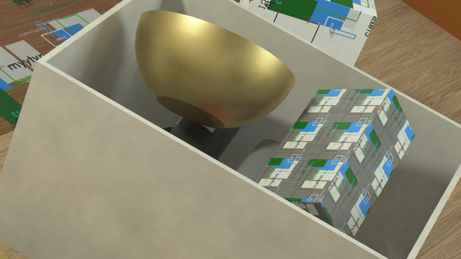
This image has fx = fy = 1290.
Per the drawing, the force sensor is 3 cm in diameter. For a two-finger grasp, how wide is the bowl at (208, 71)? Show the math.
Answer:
Depth ≈ 134.5 cm
Edge pixels: (135, 42), (278, 105)
Apparent span = √((278 − 135)² + (105 − 42)²) = 156 px
Actual span = depth × apparent span ÷ focal length = 134.5 × 156 ÷ 1290 = 16.3 cm
